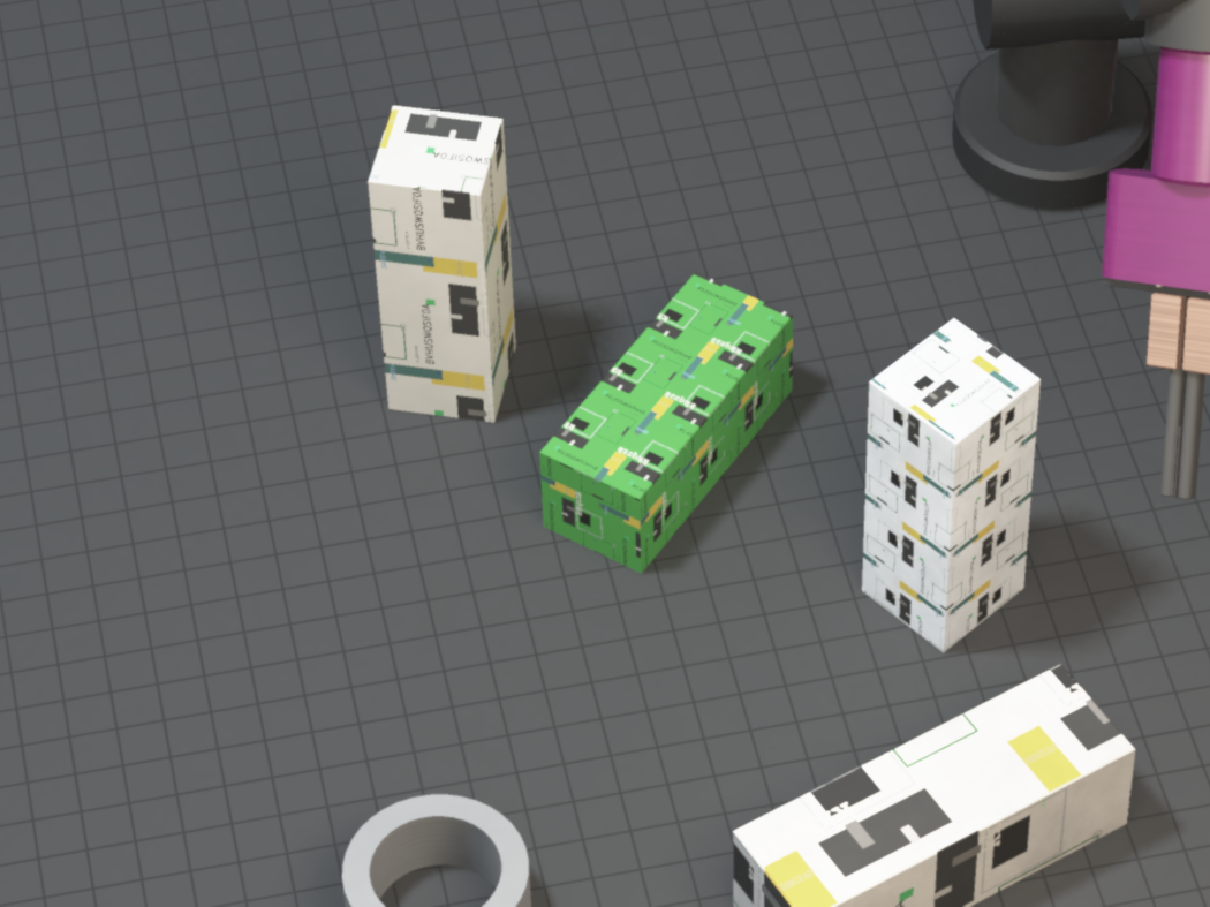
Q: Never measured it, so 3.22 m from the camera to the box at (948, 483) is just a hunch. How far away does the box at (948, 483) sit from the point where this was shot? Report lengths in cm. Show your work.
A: Physical size ≈ 9.9 cm
Edge pixels: (867, 478), (1030, 491)
Size in the image = sqrt((1030 - 867)^2 + (491 - 478)^2) = 164 px
Focal length ≈ 4260 px
Depth = focal length * physical size / size in the image = 4260 * 9.9 / 164 = 257.2 cm
